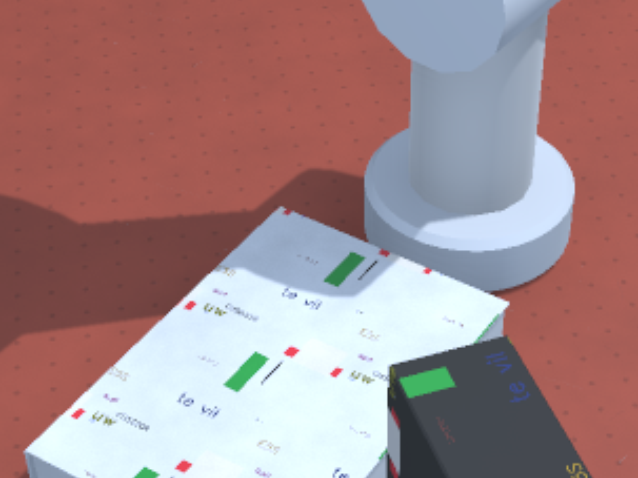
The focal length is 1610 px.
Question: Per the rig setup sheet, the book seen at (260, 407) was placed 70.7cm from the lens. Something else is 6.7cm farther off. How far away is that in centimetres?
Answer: 77.4cm

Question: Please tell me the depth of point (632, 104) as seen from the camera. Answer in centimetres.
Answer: About 91.1cm

